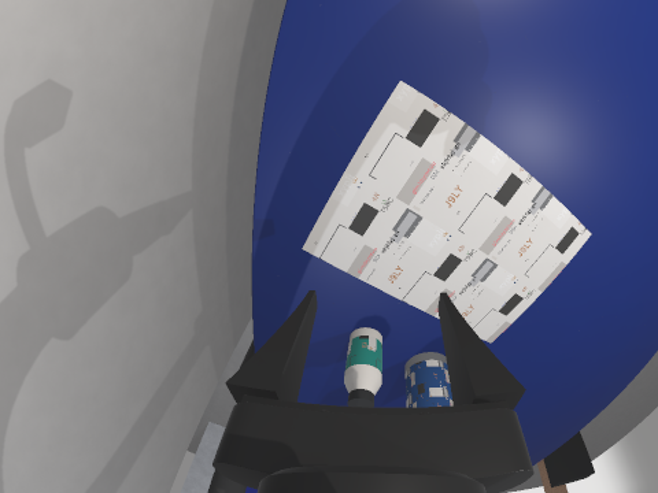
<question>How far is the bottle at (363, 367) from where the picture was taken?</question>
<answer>around 31.9 cm</answer>
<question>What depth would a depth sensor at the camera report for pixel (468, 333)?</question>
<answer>around 11.9 cm</answer>
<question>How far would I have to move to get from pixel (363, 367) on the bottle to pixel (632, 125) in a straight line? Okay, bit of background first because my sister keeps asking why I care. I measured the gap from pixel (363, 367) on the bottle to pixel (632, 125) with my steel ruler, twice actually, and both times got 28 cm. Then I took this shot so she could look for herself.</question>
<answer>28 cm</answer>
